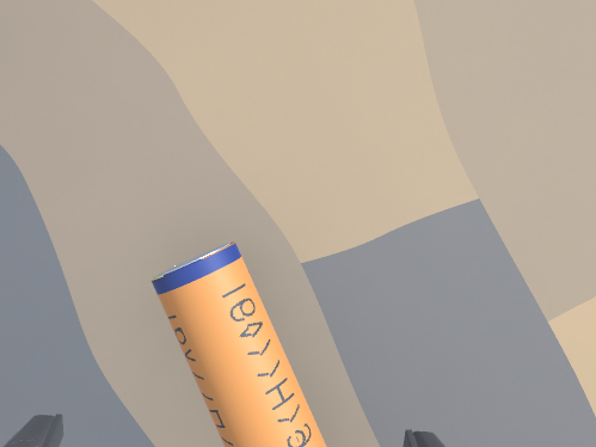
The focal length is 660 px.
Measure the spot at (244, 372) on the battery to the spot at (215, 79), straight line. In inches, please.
Approximately 2.4 in.
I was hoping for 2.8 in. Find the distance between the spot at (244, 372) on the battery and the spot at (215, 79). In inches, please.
Approximately 2.4 in.
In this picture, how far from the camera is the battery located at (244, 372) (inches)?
Approximately 4.8 in.
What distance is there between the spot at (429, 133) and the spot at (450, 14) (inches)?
Approximately 0.9 in.
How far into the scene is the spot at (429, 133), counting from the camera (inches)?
Approximately 5.4 in.
